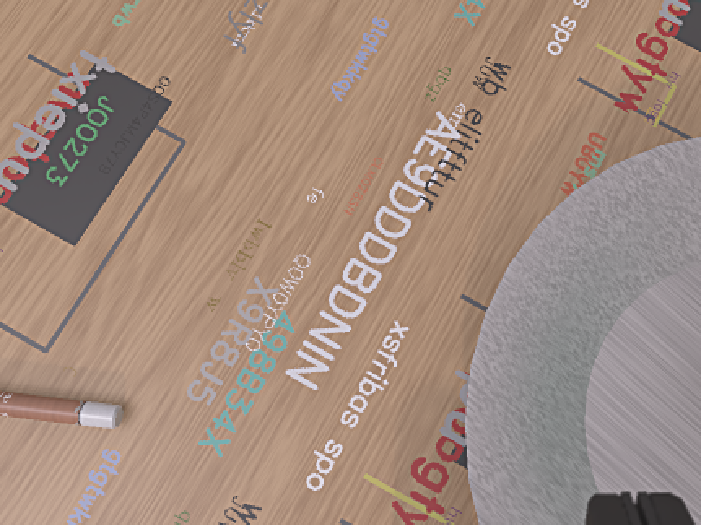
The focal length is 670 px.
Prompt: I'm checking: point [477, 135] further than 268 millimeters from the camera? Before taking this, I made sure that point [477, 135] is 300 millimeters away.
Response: yes

